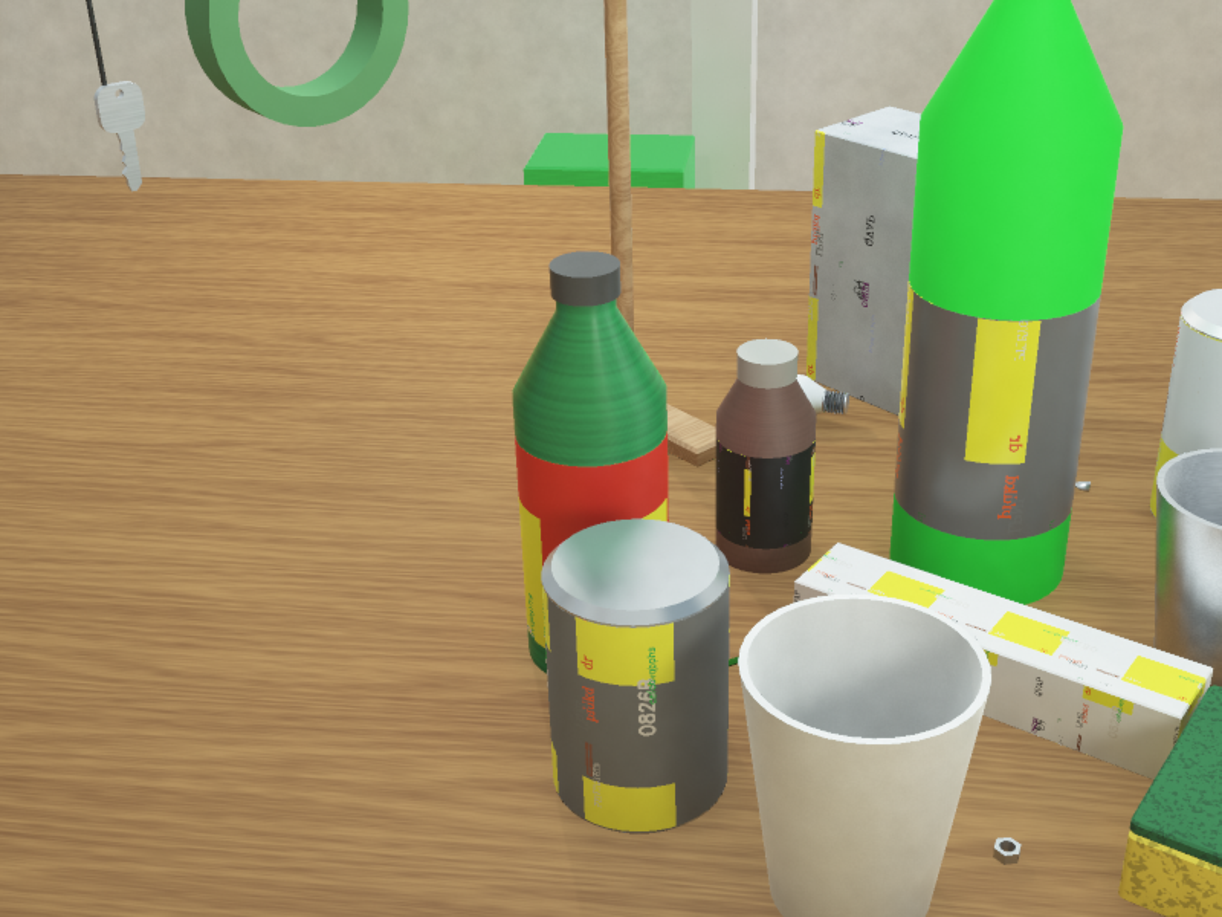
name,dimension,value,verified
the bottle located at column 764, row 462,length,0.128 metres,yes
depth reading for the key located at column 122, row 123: 0.719 metres
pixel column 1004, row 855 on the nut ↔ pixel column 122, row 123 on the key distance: 0.512 metres
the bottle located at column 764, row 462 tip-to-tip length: 0.128 metres
